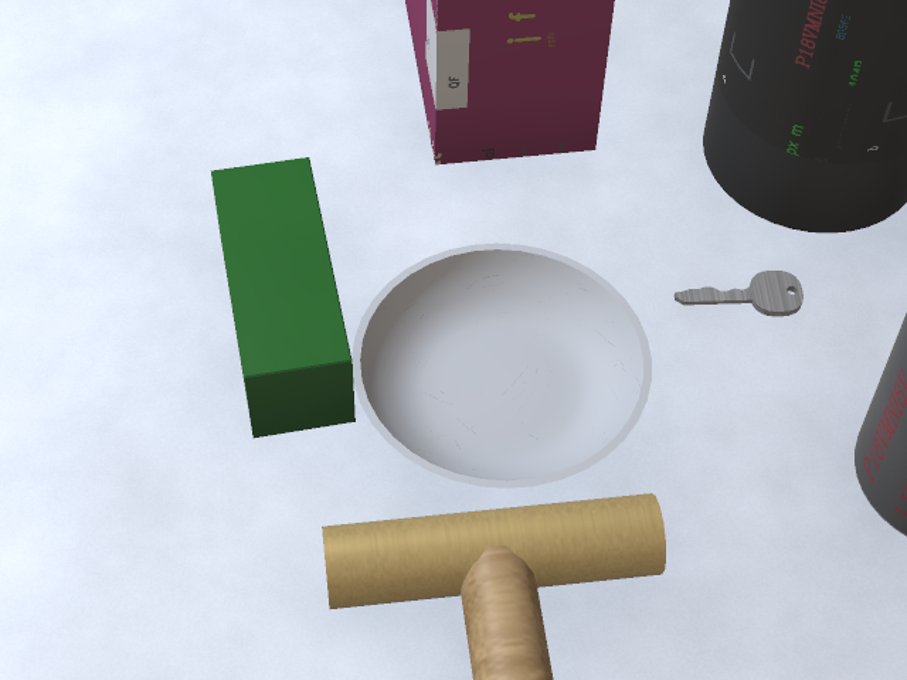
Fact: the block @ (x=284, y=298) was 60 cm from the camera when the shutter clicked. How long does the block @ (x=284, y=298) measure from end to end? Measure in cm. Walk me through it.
Distance ≈ 60.0 cm, as given
Edge pixels: (264, 163), (307, 427)
Size in pixels = √((307 - 264)² + (427 - 163)²) = 267 px
Focal length ≈ 1670 px
True size = distance · size in pixels / focal length = 60.0 · 267 / 1670 = 9.6 cm
